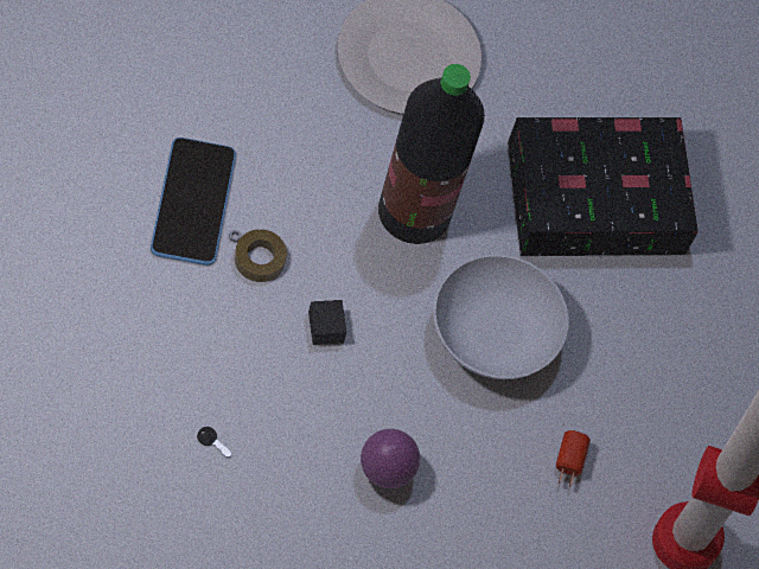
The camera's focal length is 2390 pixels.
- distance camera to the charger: 2.7 meters.
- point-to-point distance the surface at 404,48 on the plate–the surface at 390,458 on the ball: 0.6 meters.
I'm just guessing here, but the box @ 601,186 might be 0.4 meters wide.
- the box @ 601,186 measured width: 0.2 meters.
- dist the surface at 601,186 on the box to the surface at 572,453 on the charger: 0.3 meters.
